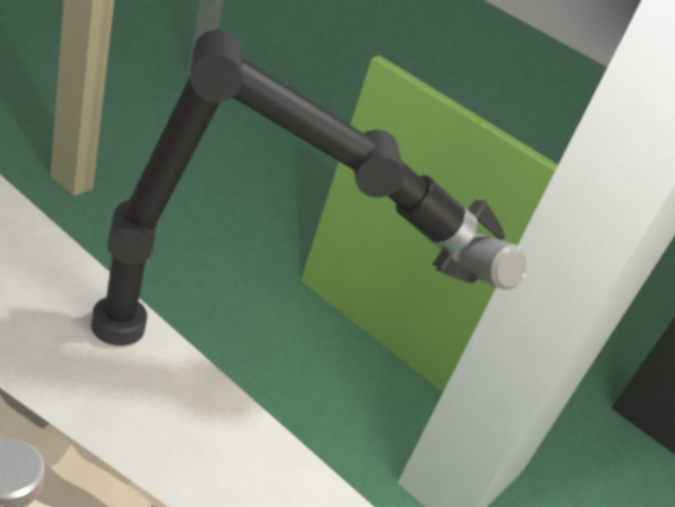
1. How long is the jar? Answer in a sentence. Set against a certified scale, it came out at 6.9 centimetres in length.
It's 6.9 centimetres long.
